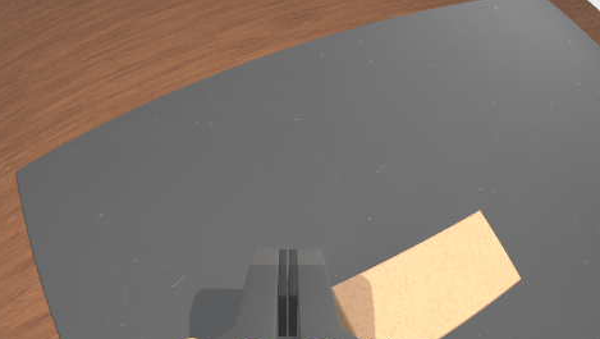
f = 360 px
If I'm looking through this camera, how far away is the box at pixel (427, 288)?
13.8 centimetres
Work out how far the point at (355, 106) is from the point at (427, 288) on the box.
18.8 centimetres
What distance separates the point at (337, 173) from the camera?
25.9 centimetres
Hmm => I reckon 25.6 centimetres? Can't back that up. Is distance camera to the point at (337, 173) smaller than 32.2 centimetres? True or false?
true
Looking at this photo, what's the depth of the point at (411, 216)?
24.6 centimetres
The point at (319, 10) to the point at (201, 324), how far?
181.9 centimetres
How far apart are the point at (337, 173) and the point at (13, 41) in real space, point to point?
217.8 centimetres
